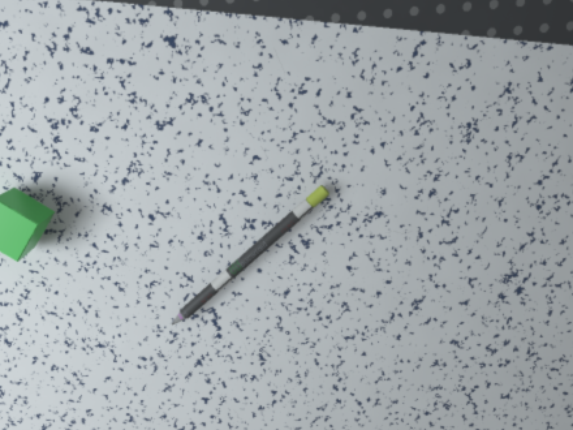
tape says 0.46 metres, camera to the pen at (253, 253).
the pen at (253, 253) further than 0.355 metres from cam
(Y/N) Y
